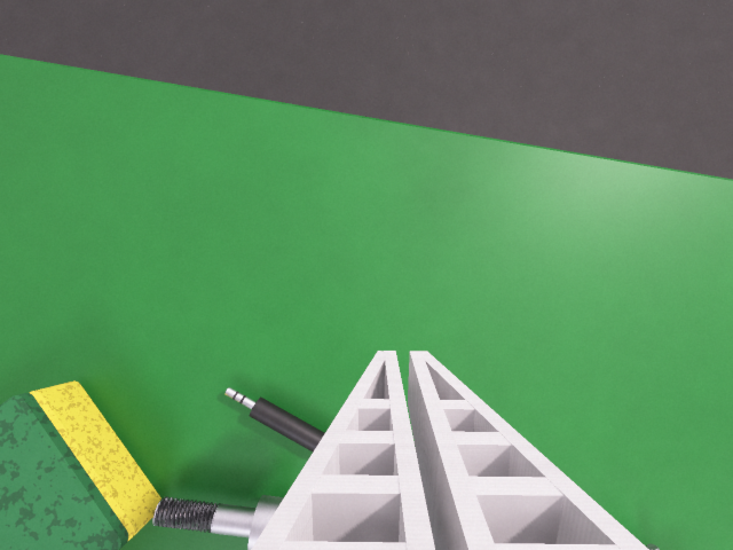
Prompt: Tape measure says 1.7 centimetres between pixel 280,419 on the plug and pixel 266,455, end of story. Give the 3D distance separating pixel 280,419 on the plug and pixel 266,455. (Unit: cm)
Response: 1.7

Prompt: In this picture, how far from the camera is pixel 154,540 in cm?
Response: 12.2

